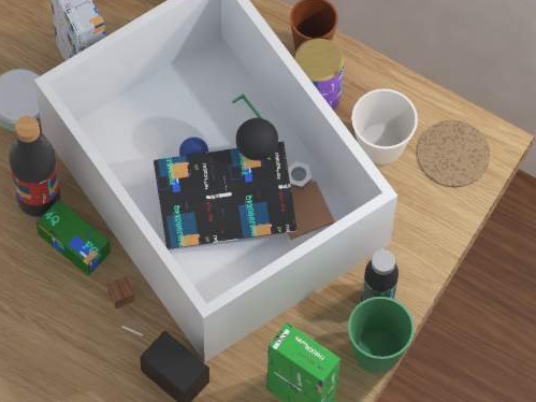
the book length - 18 cm.
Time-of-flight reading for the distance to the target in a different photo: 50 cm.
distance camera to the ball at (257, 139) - 344 cm.
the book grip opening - 12 cm.
